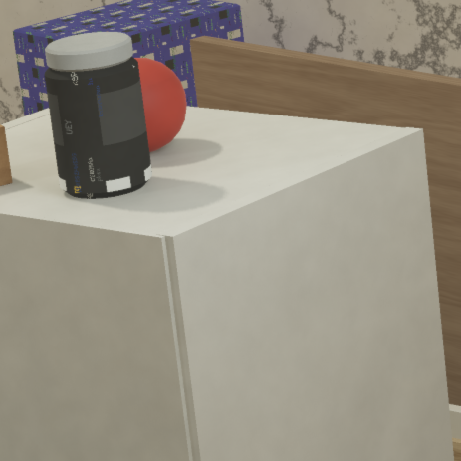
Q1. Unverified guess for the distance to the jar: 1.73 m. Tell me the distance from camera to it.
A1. 1.87 m.

